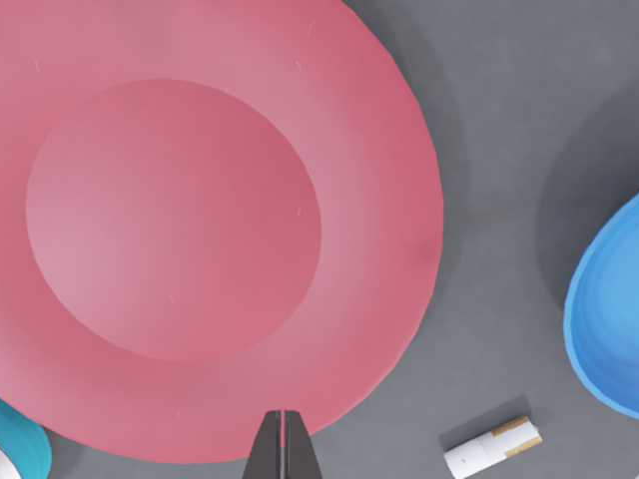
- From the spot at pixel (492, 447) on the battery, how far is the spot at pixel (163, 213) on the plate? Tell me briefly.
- About 21.2 cm.
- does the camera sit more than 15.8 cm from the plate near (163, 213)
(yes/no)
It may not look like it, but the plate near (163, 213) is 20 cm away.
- yes
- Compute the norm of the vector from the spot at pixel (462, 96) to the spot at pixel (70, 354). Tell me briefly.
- Straight line: 22.7 cm.
